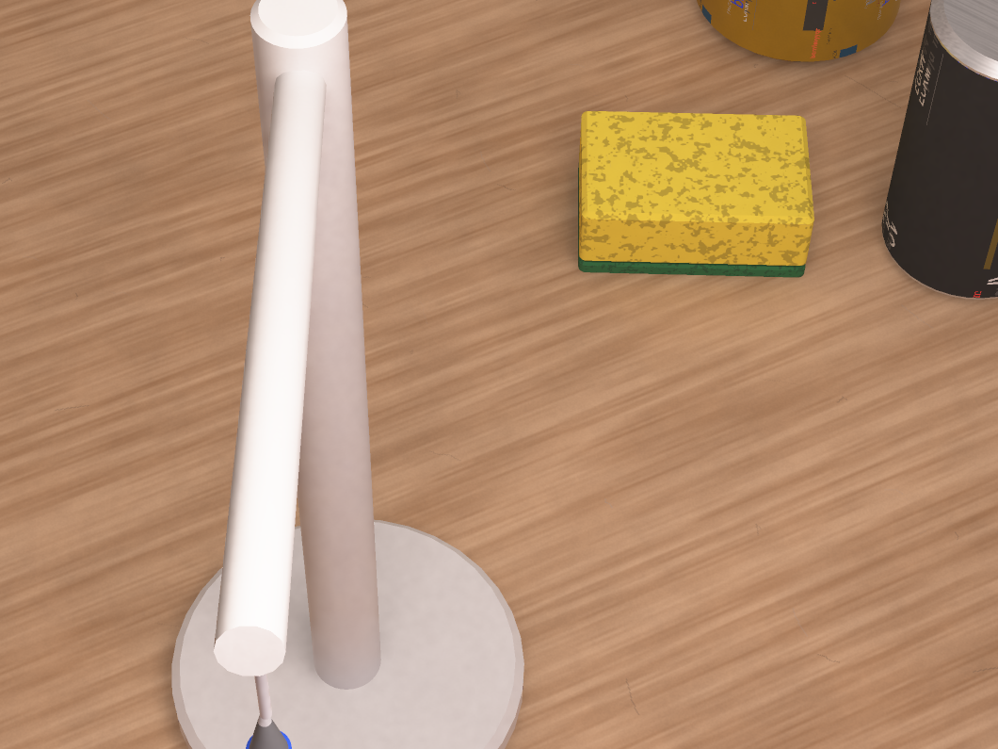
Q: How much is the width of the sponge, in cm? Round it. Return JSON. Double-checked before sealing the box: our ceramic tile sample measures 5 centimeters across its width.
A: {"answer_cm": 9}
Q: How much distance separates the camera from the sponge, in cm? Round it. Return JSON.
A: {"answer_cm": 84}
